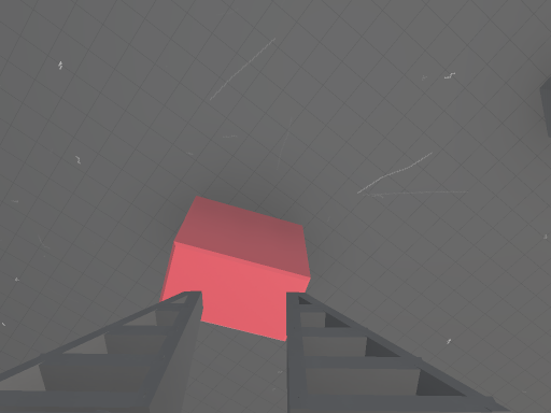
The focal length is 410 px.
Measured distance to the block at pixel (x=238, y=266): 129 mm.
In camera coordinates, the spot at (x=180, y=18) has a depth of 140 mm.
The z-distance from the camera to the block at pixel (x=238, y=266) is 129 mm.
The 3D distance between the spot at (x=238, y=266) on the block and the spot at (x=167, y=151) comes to 58 mm.
